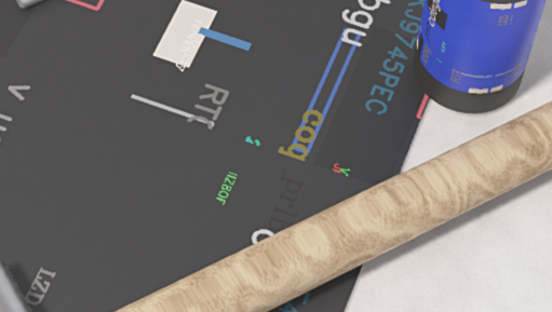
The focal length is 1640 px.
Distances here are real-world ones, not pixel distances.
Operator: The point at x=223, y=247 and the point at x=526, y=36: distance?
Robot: Approximately 14.6 centimeters.
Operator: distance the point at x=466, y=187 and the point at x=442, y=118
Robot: Approximately 5.6 centimeters.
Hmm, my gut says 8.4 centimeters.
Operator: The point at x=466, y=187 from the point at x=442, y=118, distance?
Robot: Approximately 5.6 centimeters.
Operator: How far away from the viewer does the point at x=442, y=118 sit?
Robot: Approximately 68.8 centimeters.
